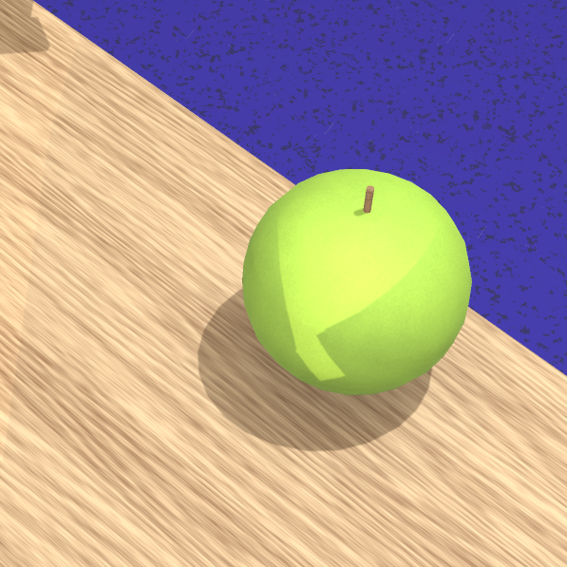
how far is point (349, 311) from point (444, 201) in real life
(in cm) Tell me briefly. Around 141.8 centimeters.
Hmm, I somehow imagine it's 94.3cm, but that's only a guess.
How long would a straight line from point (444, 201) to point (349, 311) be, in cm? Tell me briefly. It comes to 141.8 centimeters.
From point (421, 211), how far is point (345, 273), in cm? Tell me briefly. Roughly 3.6 centimeters in a straight line.
